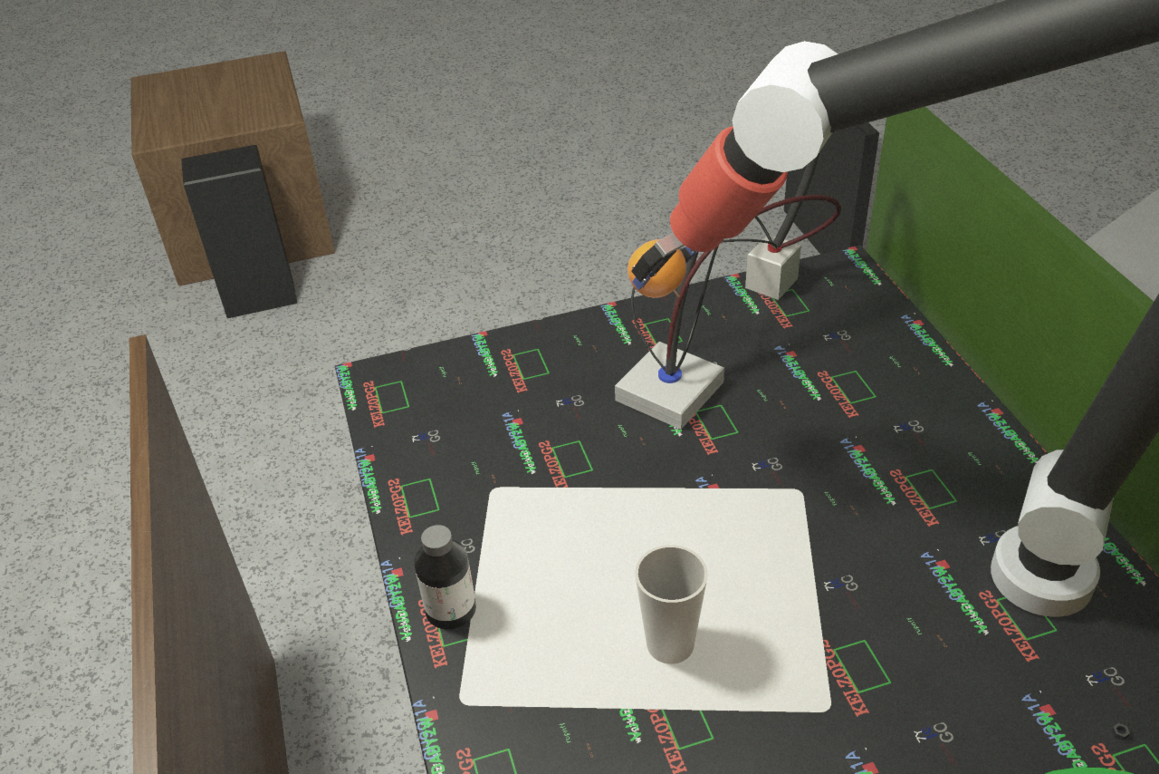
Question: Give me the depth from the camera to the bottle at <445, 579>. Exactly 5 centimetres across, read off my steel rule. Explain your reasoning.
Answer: Real size = 5.0 cm (as stated)
Opposite edges: (418, 582), (470, 572)
Size in the image = sqrt((470 - 418)**2 + (582 - 572)**2) = 53 px
Focal length ~ 1110 px
Depth = focal length * real size / size in the image = 1110 * 5.0 / 53 = 104.7 cm
